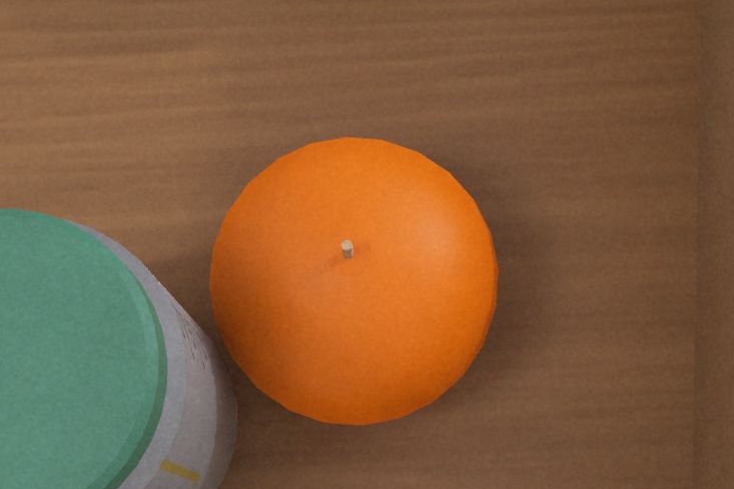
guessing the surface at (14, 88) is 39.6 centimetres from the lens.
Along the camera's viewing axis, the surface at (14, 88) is 44 centimetres out.
